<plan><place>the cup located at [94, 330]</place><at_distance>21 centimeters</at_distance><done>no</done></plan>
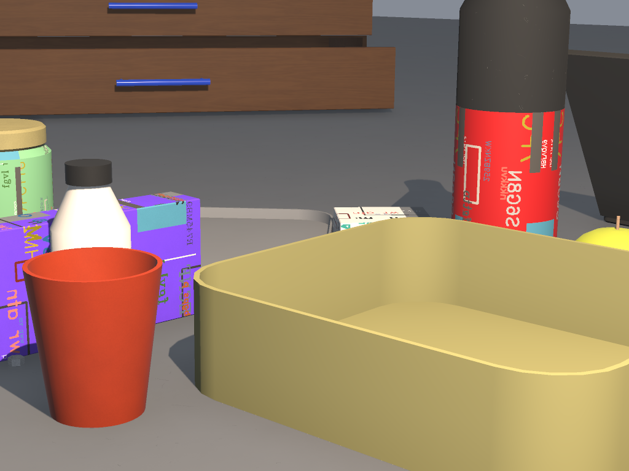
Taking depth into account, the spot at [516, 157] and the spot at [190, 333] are 29 centimeters apart.
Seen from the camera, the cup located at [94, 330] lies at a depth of 66 centimeters.
